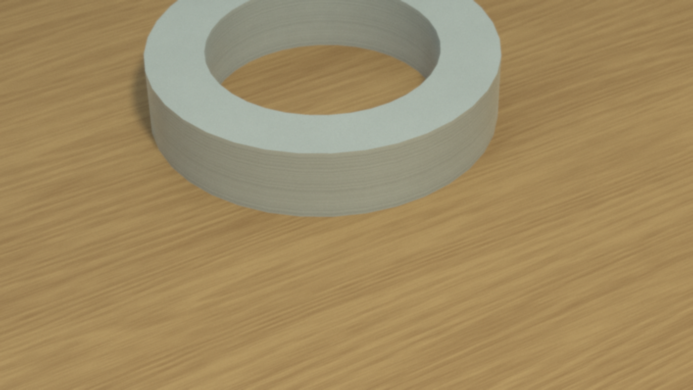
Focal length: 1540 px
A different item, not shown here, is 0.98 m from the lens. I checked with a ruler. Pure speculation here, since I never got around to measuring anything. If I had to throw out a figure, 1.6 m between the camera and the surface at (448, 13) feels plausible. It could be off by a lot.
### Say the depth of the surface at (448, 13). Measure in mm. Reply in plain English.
509 millimeters or so.

